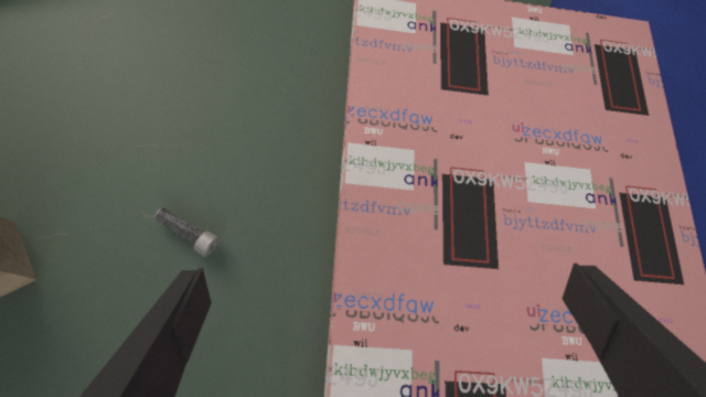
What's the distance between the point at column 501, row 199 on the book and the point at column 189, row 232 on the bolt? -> 13.1 centimeters
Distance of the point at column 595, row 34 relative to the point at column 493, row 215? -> 12.1 centimeters
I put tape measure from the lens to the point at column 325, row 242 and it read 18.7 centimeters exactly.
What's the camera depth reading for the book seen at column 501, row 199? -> 18.5 centimeters
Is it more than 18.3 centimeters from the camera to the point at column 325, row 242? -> yep
